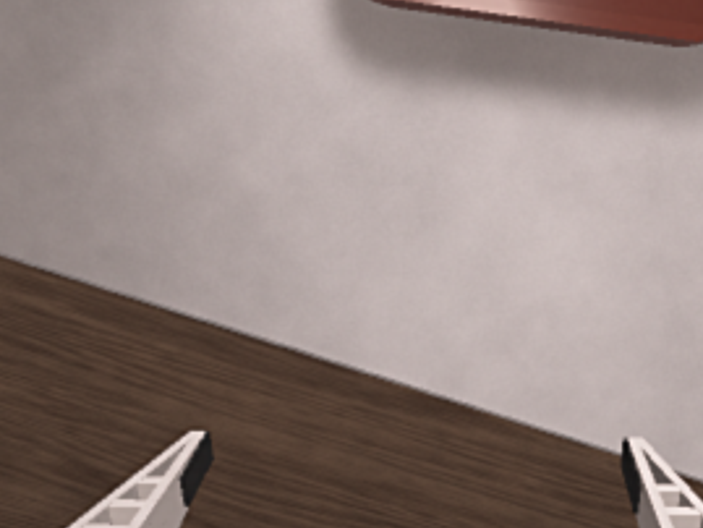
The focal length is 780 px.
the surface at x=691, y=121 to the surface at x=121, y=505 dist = 22.4 centimeters
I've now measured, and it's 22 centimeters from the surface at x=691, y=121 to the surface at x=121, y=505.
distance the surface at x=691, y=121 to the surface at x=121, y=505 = 22 centimeters
